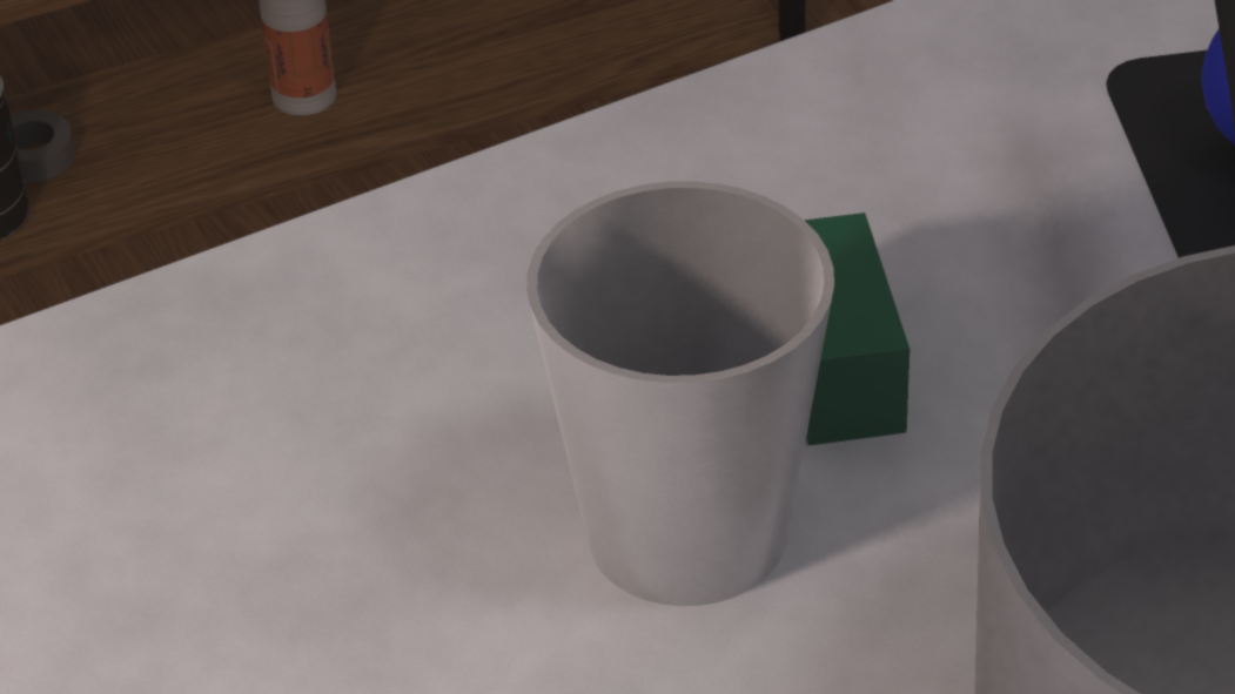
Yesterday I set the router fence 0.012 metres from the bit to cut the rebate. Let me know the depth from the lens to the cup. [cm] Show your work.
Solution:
Actual size ≈ 7.8 cm
Opposite edges: (559, 422), (820, 359)
Size in pixels = √((820 − 559)² + (422 − 359)²) = 268 px
Focal length ≈ 3220 px
Distance from the camera = focal length × actual size / size in pixels = 3220 × 7.8 / 268 = 93.7 cm
